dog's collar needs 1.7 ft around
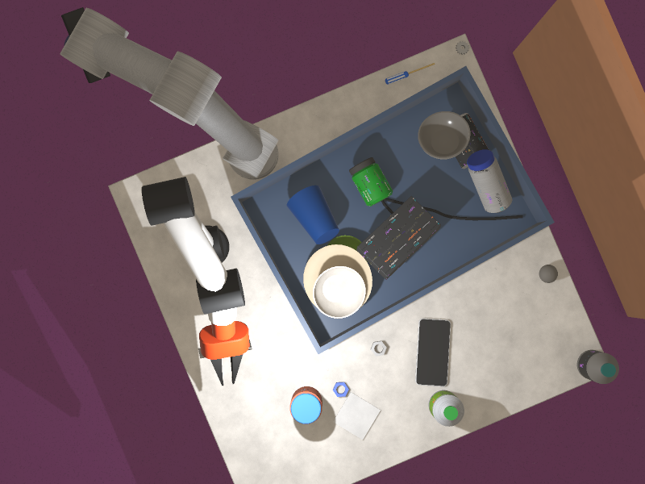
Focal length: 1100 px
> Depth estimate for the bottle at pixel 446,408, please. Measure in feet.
7.9 ft.
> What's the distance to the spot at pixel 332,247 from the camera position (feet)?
8.2 ft.
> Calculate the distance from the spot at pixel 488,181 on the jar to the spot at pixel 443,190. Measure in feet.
0.5 ft.
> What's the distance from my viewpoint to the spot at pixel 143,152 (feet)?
11.1 ft.
